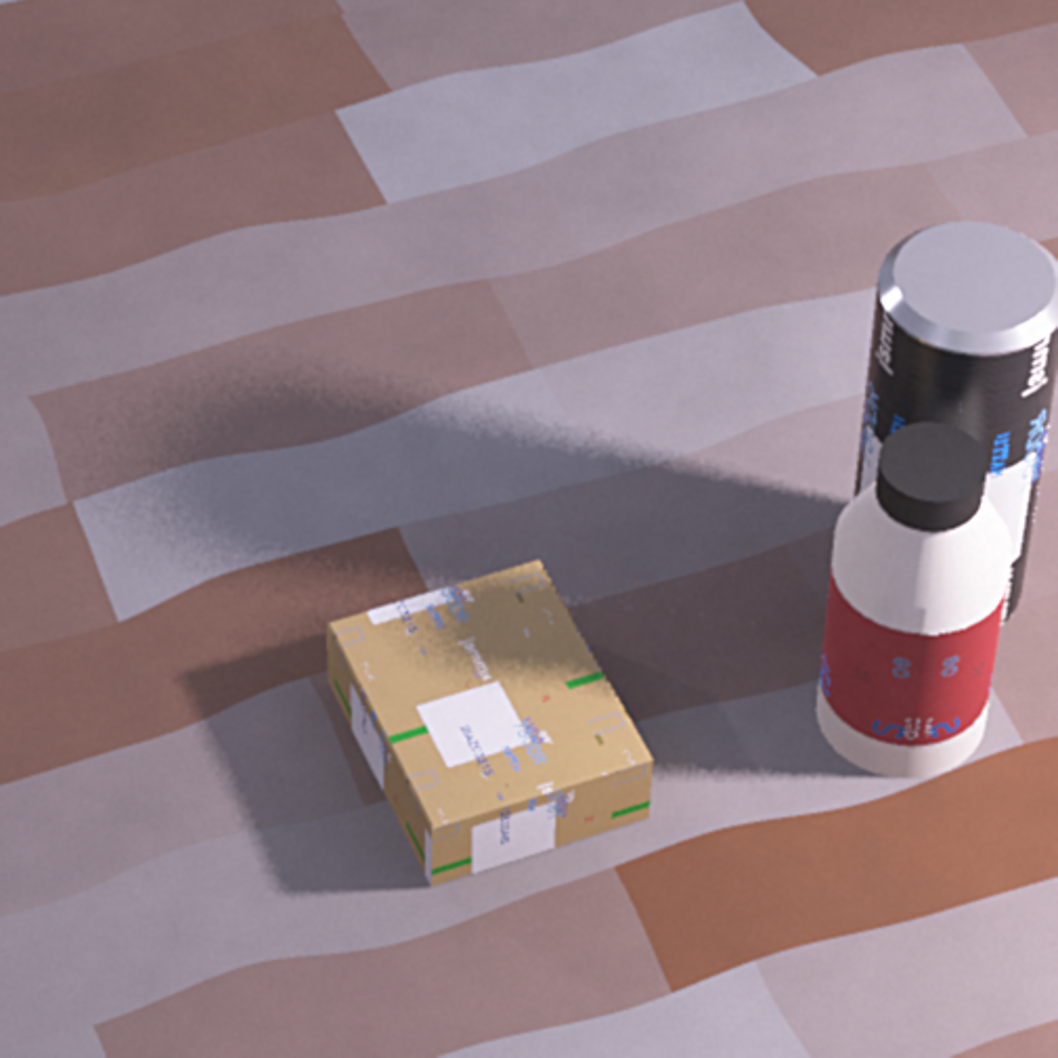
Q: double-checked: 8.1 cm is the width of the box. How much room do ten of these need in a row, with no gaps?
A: 81 cm.
